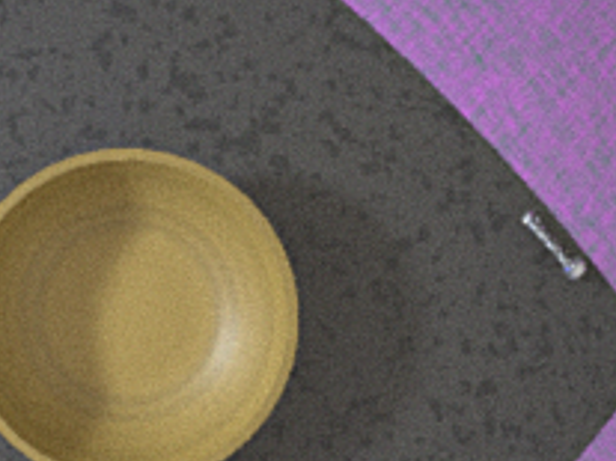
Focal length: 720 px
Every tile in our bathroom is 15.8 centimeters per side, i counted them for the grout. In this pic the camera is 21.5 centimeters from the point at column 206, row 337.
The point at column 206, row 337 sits 21.5 centimeters from the camera.
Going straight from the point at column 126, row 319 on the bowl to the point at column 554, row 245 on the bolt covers 14.4 centimeters.
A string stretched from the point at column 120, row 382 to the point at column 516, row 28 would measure 17.8 centimeters.
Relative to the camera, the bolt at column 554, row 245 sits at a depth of 23.8 centimeters.
